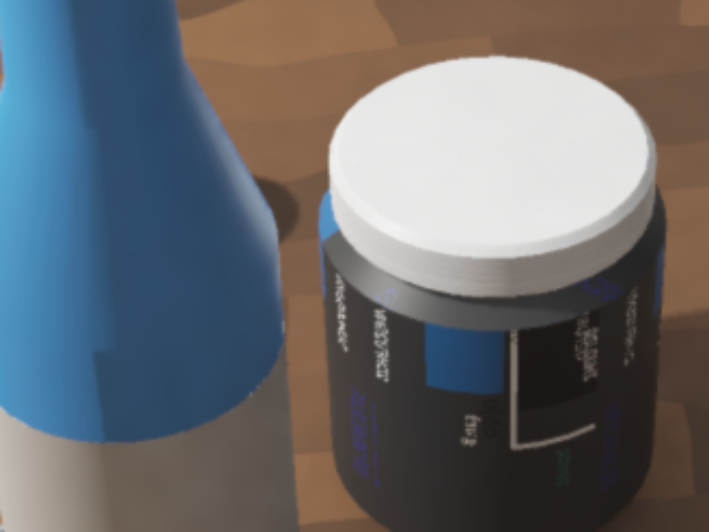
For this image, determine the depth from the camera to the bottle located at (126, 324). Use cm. 43.5
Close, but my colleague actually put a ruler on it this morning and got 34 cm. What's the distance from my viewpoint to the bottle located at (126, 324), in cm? 34
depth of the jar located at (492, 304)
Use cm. 41.3
